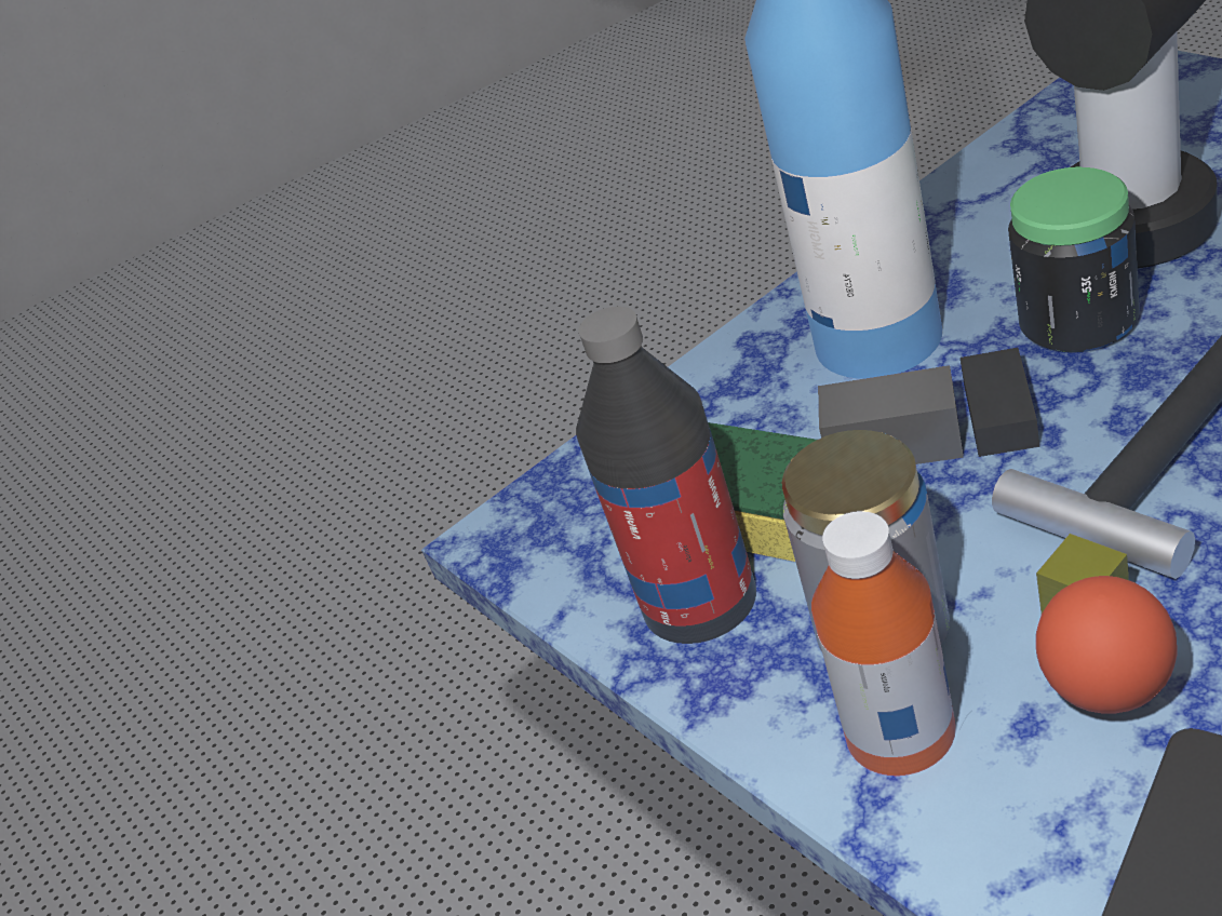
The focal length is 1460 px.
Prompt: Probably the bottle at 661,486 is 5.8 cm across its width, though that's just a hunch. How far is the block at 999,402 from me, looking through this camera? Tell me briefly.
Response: Seen from the camera, the block at 999,402 lies at a depth of 88.8 cm.

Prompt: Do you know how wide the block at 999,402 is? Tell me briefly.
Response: The block at 999,402 has a width of 3.7 cm.

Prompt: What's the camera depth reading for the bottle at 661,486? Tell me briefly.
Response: The z-distance from the camera to the bottle at 661,486 is 75.1 cm.

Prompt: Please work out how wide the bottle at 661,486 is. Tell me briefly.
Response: For the bottle at 661,486, the width is 6.6 cm.

